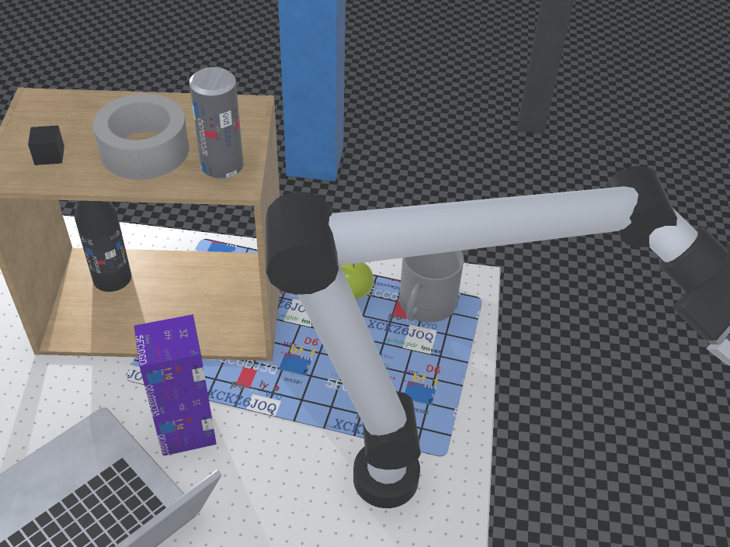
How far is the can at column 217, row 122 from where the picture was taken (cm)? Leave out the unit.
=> 104.7
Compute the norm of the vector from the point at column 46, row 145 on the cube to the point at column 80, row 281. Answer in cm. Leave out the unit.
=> 35.7
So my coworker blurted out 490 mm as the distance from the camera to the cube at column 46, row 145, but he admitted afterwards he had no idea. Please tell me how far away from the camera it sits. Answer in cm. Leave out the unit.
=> 110.4
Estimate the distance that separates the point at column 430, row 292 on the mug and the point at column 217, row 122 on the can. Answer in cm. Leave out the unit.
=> 44.6
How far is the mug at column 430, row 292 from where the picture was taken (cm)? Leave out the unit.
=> 133.7
